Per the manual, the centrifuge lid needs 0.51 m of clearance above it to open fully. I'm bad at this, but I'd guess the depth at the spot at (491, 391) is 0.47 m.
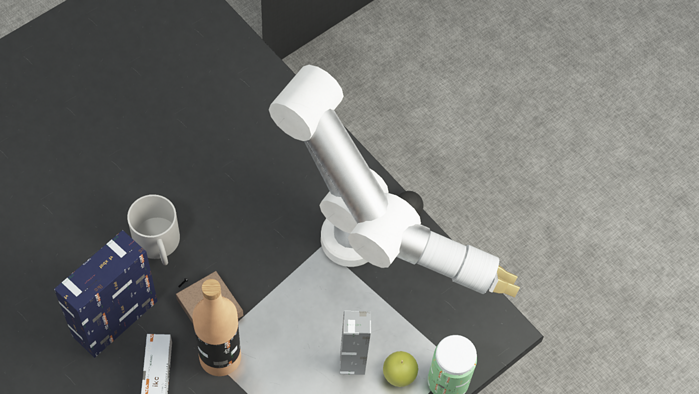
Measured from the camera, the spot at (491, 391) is 3.04 m away.
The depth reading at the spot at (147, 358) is 2.28 m.
